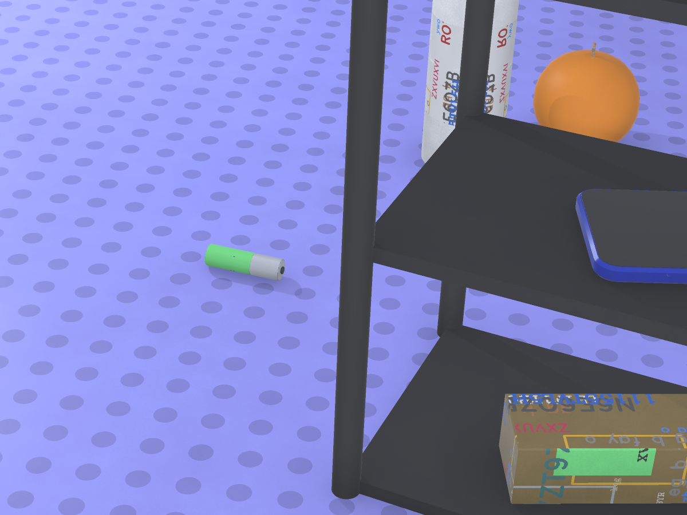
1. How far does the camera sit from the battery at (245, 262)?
88.2 cm
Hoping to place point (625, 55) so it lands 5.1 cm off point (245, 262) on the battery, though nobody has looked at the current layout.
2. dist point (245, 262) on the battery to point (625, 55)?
48.1 cm
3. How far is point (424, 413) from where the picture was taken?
76.4 cm
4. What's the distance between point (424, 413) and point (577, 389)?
9.2 cm
